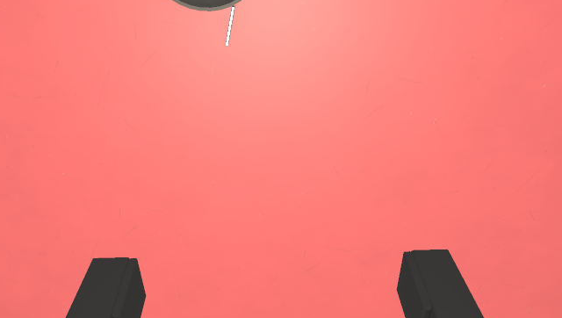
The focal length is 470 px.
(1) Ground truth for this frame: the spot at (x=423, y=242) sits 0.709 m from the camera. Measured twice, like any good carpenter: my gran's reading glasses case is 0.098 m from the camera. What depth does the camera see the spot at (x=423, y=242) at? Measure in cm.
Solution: 70.9 cm
